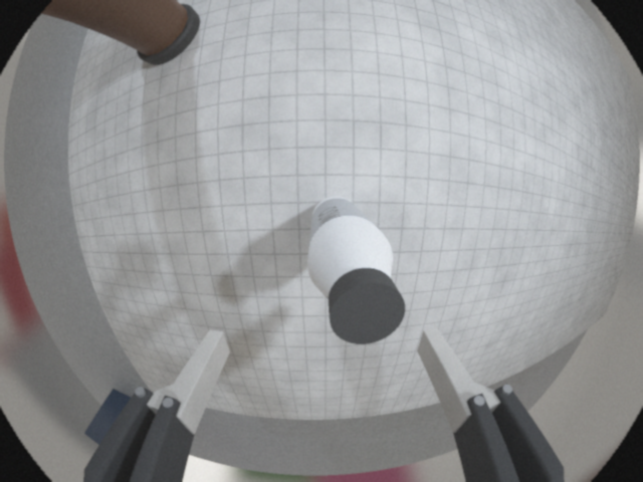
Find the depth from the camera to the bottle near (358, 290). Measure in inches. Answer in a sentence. In camera coordinates, the bottle near (358, 290) has a depth of 3 in.
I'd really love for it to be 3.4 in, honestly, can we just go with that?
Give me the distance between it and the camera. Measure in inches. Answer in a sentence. The range from the camera to the bottle near (358, 290) is 3 in.
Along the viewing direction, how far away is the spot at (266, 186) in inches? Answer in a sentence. The depth of the spot at (266, 186) is 8.7 in.
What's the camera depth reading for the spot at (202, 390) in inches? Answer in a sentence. The spot at (202, 390) is at a depth of 2.7 in.
